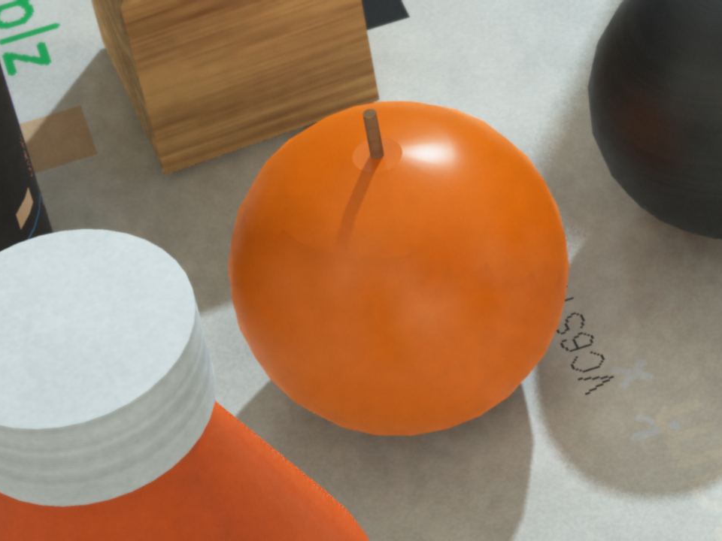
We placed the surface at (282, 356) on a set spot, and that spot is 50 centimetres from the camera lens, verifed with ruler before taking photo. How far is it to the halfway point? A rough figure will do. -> 25 centimetres
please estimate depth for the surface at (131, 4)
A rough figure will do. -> ~55 centimetres
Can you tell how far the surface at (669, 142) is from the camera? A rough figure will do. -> ~52 centimetres
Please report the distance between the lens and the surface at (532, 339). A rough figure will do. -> ~50 centimetres
